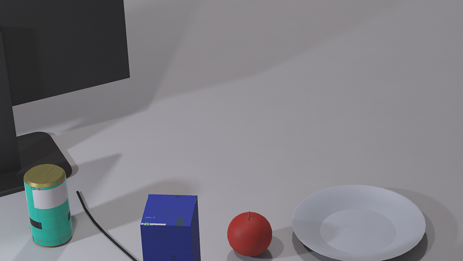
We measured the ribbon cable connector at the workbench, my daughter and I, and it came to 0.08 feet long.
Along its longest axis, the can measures 0.4 feet.
